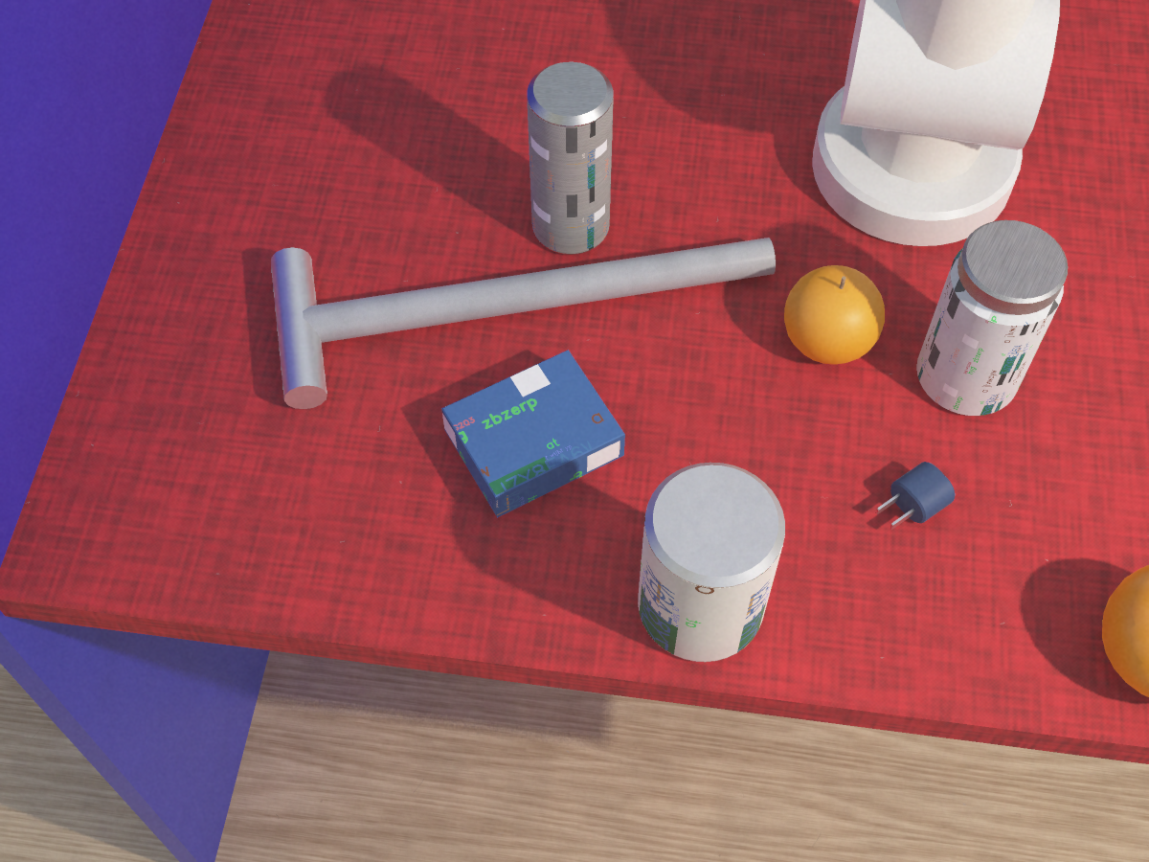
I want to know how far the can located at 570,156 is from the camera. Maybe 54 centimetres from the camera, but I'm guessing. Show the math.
Physical size ≈ 5.1 cm
Opposite edges: (529, 158), (611, 158)
Size in the image = 611 − 529 = 82 px
Focal length ≈ 1460 px
Depth = focal length × physical size ÷ size in the image = 1460 × 5.1 ÷ 82 = 90.8 cm
